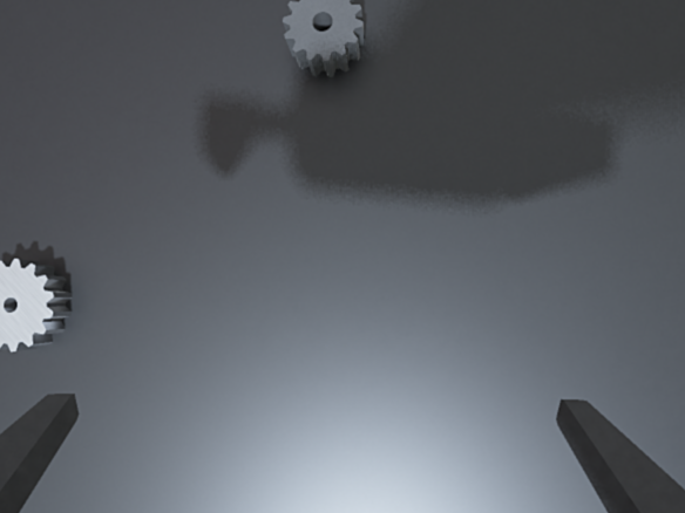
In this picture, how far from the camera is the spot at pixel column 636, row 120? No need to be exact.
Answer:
22 centimeters
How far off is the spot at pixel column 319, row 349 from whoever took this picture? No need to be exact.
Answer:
22 centimeters
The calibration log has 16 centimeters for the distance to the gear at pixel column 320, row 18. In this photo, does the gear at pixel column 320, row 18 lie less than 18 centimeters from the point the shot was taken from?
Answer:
Yes
